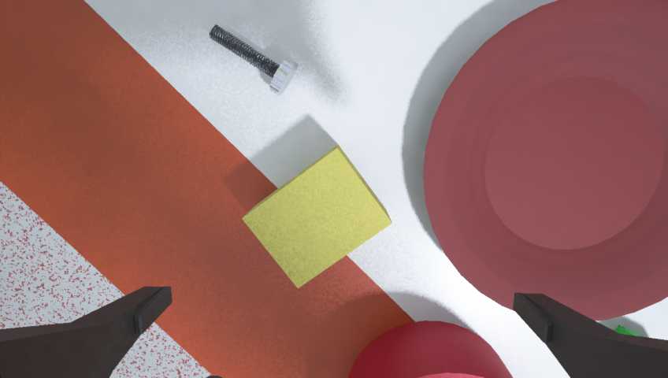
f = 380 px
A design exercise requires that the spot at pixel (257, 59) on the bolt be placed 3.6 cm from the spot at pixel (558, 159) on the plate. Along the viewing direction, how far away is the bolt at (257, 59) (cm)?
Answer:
Seen from the camera, the bolt at (257, 59) lies at a depth of 19.2 centimetres.
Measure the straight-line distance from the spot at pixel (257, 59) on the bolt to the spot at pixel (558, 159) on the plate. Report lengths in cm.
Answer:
In the real scene, the spot at pixel (257, 59) on the bolt and the spot at pixel (558, 159) on the plate are separated by 16.9 centimetres, point to point.
